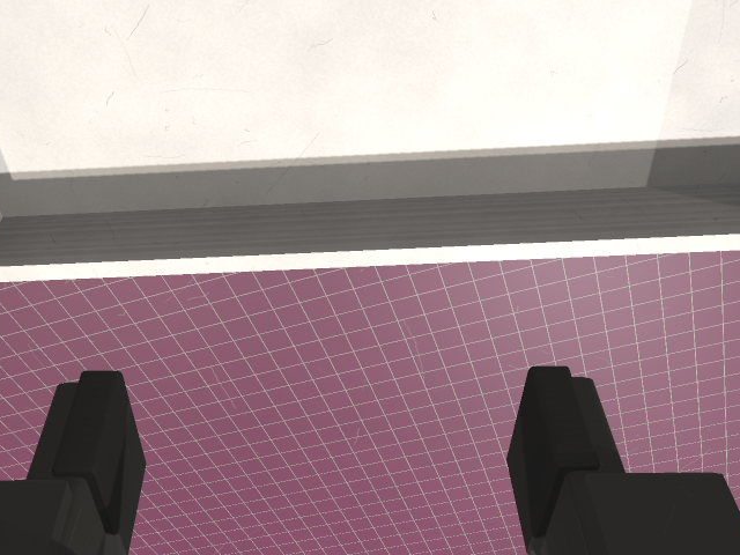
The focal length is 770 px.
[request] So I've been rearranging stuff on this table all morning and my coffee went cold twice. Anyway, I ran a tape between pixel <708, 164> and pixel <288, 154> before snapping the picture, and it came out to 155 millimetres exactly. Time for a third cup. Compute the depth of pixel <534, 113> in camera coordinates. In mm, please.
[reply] 275 millimetres.
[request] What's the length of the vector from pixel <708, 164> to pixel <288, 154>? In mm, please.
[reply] 155 millimetres.
